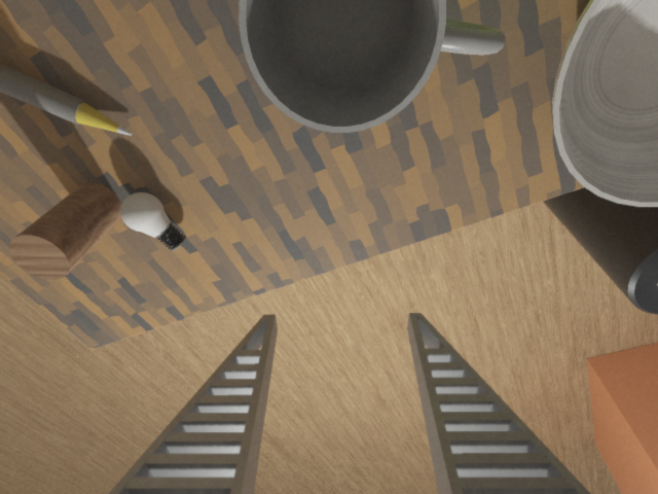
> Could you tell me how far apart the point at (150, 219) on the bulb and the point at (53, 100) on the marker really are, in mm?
Straight-line distance, the point at (150, 219) on the bulb to the point at (53, 100) on the marker: 92 millimetres.
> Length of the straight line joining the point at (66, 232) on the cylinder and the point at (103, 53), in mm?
In the real scene, the point at (66, 232) on the cylinder and the point at (103, 53) are separated by 115 millimetres, point to point.
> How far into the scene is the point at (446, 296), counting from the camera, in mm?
The range from the camera to the point at (446, 296) is 1168 millimetres.
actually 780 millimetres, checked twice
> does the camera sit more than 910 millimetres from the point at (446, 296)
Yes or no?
No.
